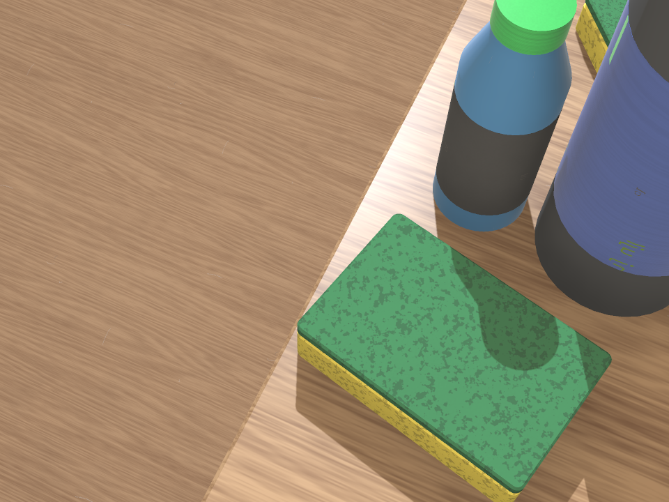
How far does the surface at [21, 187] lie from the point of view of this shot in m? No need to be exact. About 1.54 m.
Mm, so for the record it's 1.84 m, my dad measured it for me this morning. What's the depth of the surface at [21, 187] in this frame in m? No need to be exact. 1.84 m.
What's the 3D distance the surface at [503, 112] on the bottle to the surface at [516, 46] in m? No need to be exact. About 0.04 m.
